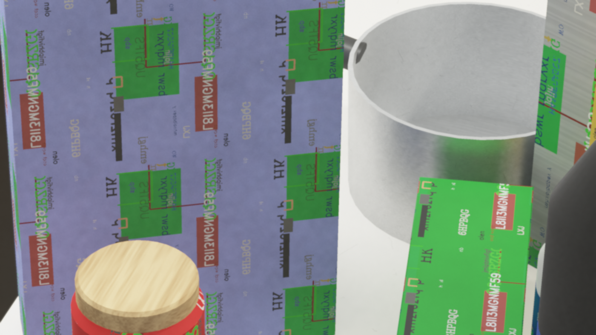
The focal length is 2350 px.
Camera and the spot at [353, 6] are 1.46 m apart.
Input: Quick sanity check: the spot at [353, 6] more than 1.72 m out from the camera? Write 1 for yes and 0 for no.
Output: 0
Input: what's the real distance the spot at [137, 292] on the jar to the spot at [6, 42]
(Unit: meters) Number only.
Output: 0.13
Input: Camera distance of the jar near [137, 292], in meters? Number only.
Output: 1.04
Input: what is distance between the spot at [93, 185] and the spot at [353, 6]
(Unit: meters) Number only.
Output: 0.39
